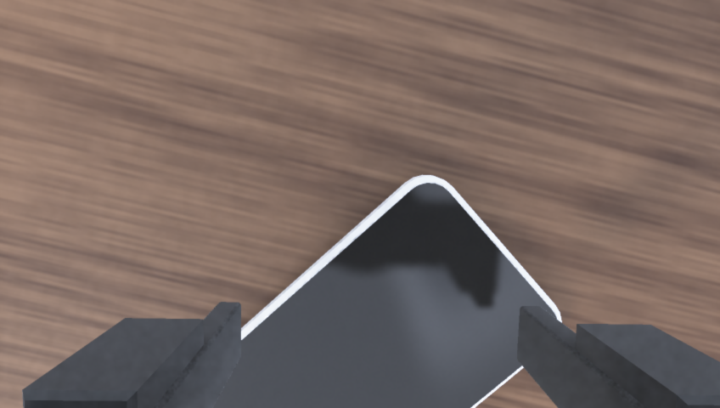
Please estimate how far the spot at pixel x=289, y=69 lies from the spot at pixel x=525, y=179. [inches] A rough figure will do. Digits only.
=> 3
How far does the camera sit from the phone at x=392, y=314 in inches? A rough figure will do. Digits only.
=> 6
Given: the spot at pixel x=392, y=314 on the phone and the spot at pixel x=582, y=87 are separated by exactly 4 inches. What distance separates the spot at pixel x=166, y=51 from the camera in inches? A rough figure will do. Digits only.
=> 6
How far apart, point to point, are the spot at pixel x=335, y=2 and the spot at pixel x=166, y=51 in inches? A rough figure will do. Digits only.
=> 2
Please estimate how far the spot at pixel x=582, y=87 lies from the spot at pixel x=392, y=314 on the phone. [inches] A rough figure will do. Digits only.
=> 4
